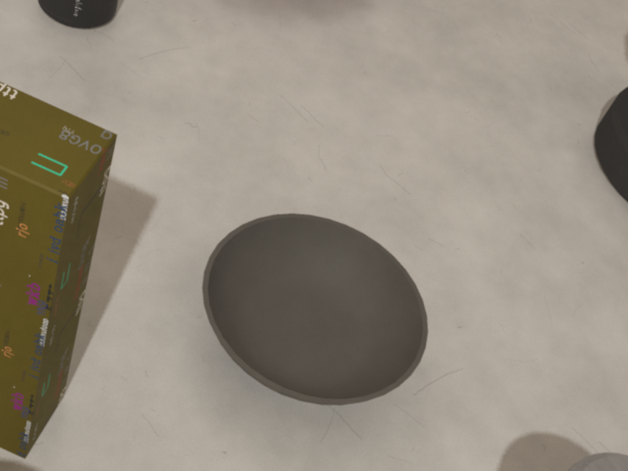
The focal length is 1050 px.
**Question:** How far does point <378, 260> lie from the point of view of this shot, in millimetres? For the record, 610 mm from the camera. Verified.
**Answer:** That's 610 mm.

